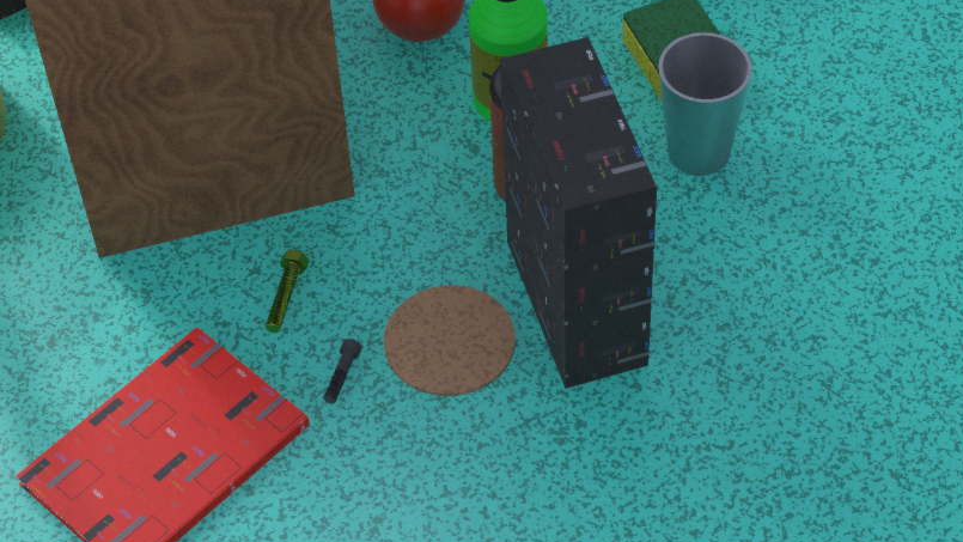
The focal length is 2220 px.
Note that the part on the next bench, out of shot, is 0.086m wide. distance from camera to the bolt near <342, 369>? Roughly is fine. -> approximately 1.7m
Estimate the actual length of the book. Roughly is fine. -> approximately 0.2m
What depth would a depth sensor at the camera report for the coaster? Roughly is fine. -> approximately 1.7m
